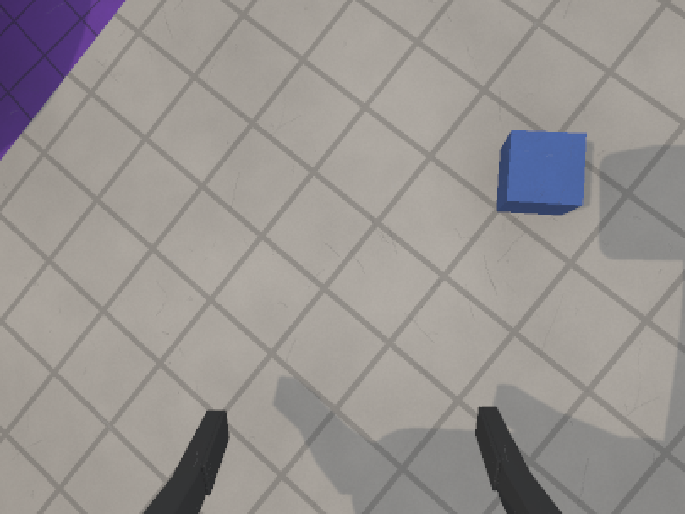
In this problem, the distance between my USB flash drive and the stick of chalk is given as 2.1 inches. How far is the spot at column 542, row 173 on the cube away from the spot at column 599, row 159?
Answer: About 1.4 inches apart.
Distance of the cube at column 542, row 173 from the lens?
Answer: Roughly 5.8 inches.
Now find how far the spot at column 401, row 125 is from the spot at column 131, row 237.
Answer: roughly 4.6 inches
